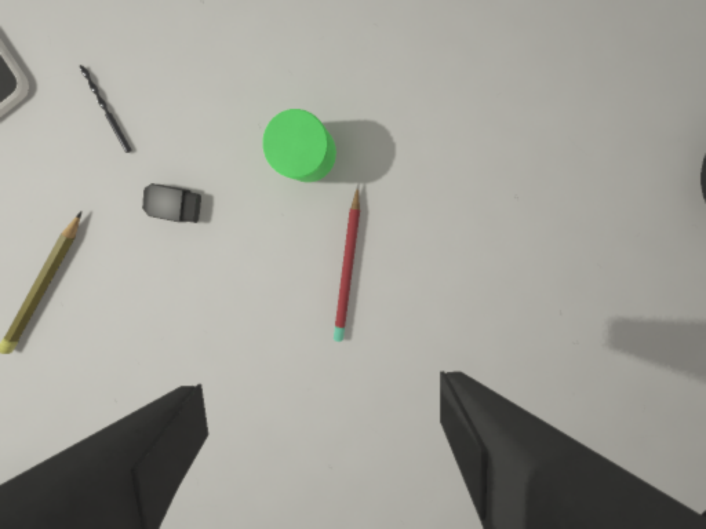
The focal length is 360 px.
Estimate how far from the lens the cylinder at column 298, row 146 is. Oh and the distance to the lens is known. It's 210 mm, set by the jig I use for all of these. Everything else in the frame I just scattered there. 210 mm
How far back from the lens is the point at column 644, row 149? 229 mm
